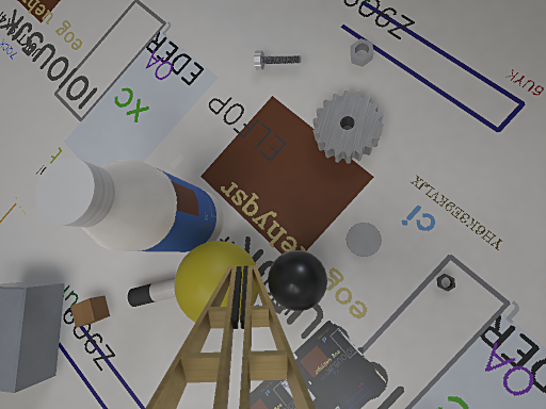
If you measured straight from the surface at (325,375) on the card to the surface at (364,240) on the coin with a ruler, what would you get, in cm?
9.6 cm
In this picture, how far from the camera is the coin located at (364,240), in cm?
23.2 cm
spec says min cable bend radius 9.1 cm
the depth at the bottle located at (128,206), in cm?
15.8 cm
